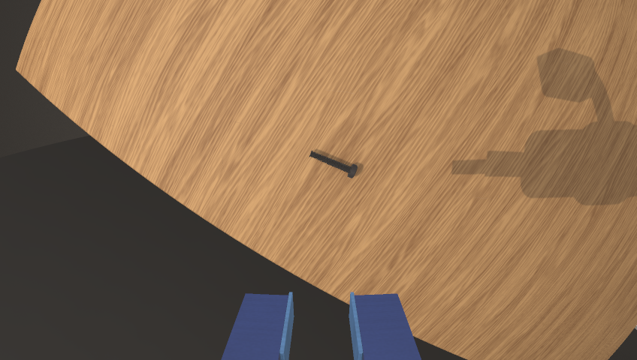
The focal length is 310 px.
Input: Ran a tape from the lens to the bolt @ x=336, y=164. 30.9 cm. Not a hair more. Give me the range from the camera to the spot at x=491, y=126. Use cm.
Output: 30.3 cm
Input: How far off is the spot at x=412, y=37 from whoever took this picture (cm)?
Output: 28.4 cm
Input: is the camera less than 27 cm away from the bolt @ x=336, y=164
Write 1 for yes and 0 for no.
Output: 0
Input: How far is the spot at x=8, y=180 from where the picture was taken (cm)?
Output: 33.8 cm
